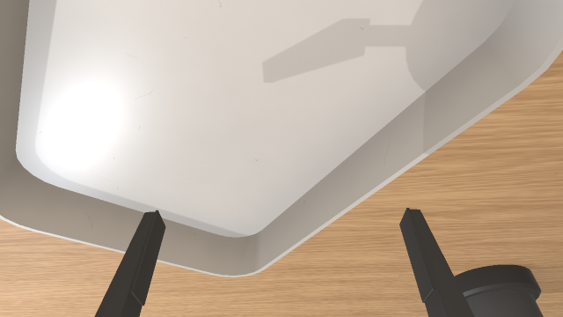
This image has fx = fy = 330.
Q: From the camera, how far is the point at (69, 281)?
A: 36.7 centimeters
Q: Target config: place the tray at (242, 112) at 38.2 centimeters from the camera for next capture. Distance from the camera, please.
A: 18.4 centimeters
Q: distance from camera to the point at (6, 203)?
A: 20.3 centimeters
